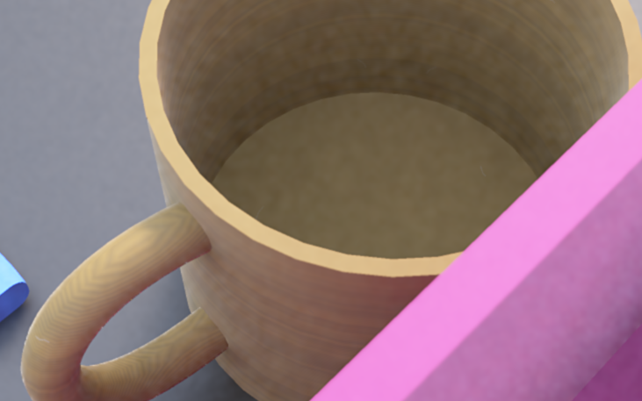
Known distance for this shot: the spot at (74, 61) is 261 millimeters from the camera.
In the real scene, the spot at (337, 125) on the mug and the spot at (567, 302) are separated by 105 millimeters, point to point.
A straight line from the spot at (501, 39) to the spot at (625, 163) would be 99 millimeters long.
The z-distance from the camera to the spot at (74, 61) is 261 millimeters.
